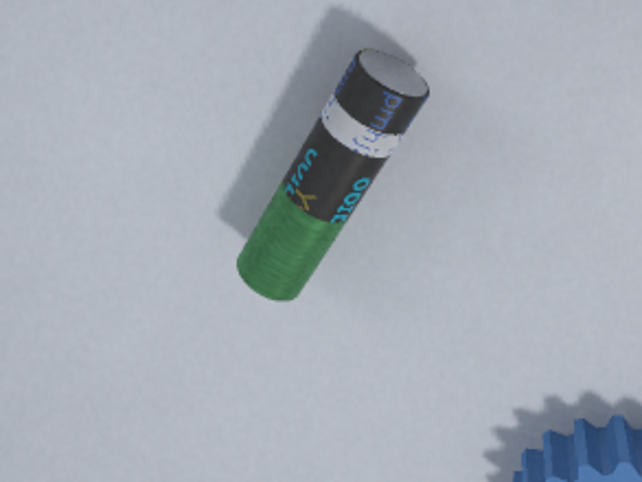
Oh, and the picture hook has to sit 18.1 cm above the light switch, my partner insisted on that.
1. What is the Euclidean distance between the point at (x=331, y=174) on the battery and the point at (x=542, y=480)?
around 10.6 cm
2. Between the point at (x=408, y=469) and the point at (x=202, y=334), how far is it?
around 7.2 cm
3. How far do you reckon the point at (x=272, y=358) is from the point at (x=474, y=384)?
around 5.5 cm
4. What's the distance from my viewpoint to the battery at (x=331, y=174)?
around 20.1 cm
